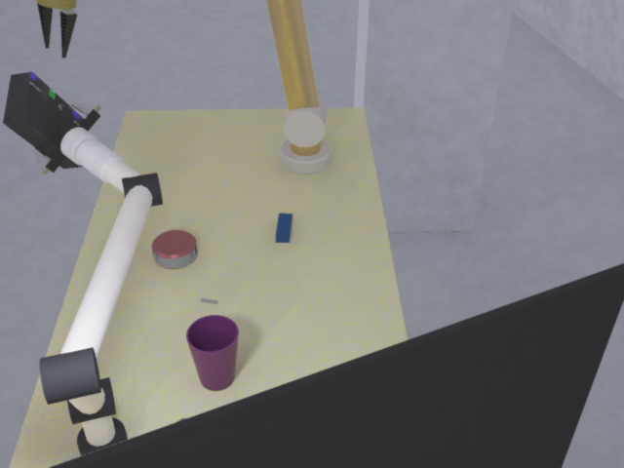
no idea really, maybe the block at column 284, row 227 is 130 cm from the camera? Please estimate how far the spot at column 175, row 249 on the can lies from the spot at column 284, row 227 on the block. Around 22.5 cm
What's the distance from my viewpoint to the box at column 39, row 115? Around 122.4 cm
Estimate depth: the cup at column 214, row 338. Around 117.8 cm
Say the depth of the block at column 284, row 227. Around 147.5 cm
